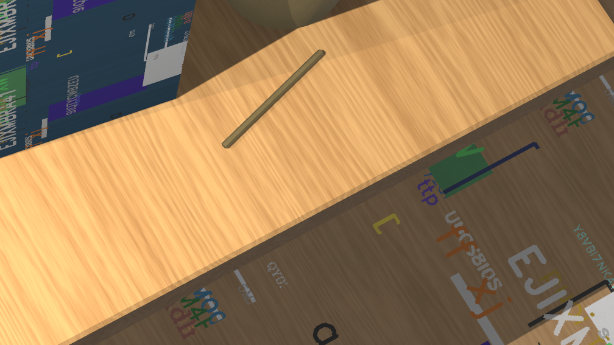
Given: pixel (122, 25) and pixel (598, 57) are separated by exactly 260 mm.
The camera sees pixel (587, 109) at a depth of 1580 mm.
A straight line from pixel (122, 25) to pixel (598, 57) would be 260 mm long.
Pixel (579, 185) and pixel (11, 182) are 790 mm apart.
